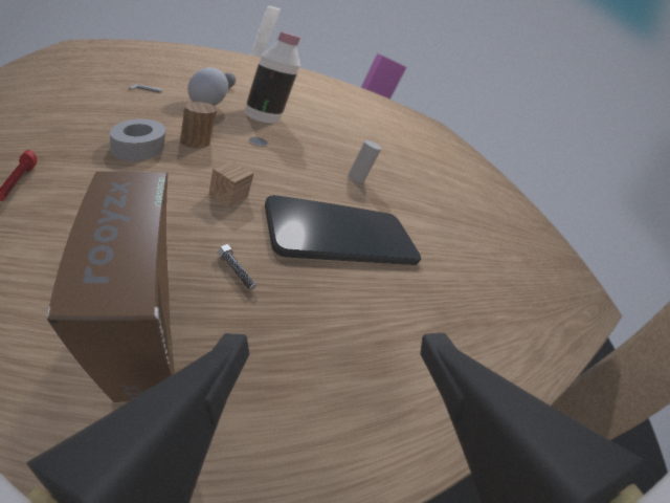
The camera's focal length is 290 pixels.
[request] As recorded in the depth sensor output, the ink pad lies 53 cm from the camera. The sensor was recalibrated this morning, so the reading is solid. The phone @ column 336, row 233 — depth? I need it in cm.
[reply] 24.1
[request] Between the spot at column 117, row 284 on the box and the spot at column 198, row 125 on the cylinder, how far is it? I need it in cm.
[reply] 24.5
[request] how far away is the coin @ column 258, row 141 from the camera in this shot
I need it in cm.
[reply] 32.4
